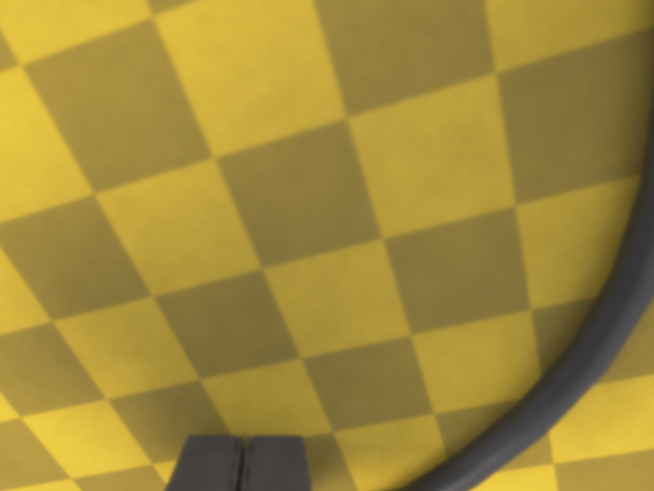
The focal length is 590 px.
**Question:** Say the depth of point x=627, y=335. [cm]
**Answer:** 8.7 cm

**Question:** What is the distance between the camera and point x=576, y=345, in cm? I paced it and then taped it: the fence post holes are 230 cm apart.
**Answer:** 9.1 cm

